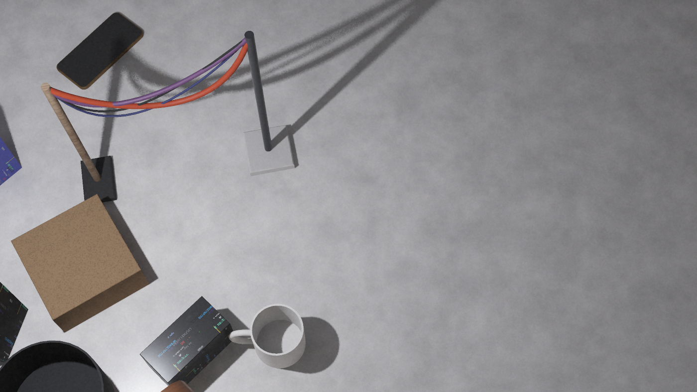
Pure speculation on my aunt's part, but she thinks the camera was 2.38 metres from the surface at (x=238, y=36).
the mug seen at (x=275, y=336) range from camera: 1.55 metres
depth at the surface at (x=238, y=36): 1.78 metres
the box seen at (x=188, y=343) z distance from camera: 1.47 metres
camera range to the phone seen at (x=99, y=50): 1.76 metres
